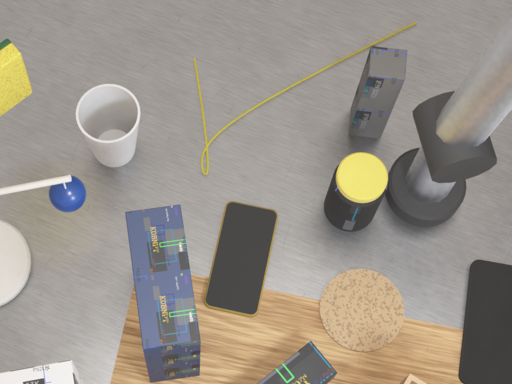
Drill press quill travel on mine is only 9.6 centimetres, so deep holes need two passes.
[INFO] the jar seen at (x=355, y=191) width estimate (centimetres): 6.2
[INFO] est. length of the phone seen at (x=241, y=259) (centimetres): 14.1
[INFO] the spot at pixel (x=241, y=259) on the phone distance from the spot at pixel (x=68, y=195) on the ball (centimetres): 30
